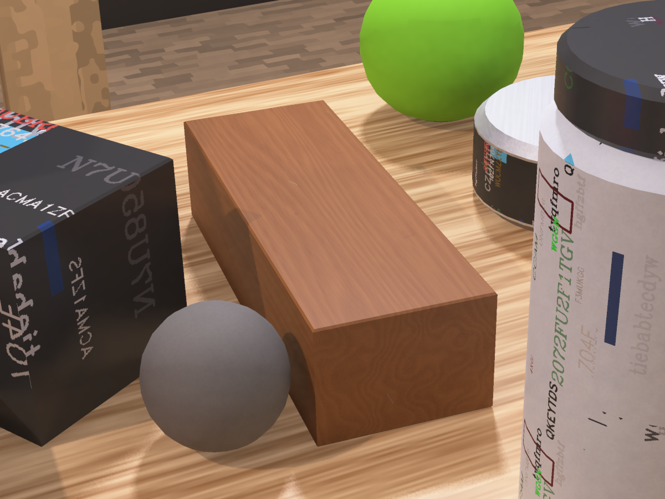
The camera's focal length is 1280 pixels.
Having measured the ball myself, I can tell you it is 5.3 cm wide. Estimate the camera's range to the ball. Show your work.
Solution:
True size = 5.3 cm (given)
Endpoints: (157, 425), (272, 326)
Apparent size = √((272 - 157)² + (425 - 326)²) = 152 px
Distance = focal length · true size / apparent size = 1280 · 5.3 / 152 = 44.6 cm
